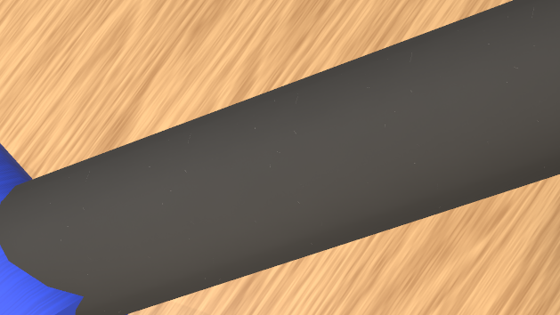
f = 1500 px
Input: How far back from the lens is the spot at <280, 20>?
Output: It's roughly 44in from the lens.
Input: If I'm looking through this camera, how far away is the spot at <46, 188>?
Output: Approximately 26in.
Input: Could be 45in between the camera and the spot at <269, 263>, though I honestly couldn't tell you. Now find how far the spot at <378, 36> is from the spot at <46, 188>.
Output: Approximately 19in.
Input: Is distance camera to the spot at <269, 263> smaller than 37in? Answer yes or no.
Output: Yes
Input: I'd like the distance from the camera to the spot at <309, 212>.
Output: Its depth is about 24in.
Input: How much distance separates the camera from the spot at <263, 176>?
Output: Approximately 24in.
